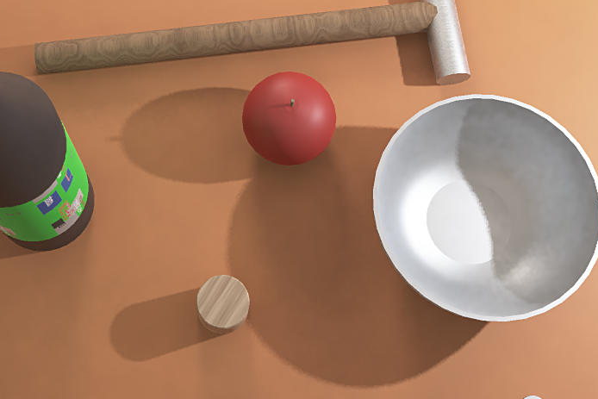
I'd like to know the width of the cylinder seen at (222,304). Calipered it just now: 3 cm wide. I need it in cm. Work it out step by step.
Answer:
Physical size = 3.0 cm (as stated)
No estimate is needed, so the answer is 3.0 cm.
